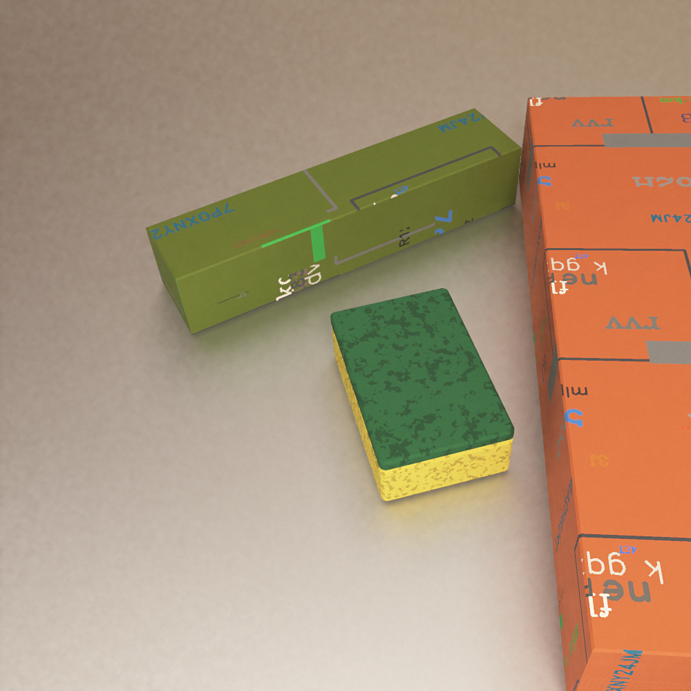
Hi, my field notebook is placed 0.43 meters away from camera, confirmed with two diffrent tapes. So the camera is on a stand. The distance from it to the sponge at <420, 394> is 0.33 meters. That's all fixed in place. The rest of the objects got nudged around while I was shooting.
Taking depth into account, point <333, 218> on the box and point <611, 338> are 0.14 meters apart.
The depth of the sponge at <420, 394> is 0.33 meters.
